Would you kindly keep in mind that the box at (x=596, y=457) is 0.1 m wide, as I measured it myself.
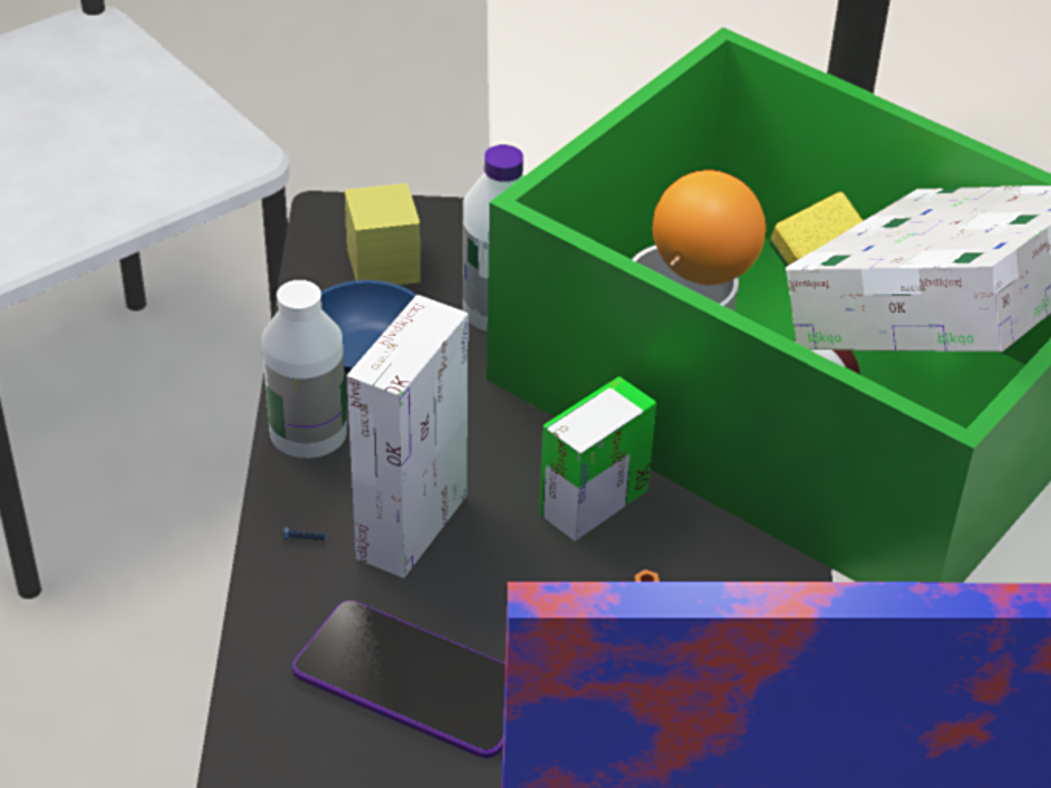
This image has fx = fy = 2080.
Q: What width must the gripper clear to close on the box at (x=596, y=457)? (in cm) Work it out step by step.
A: Actual span = 10.0 cm (your figure)
There's nothing to calculate: the width is 10.0 cm.
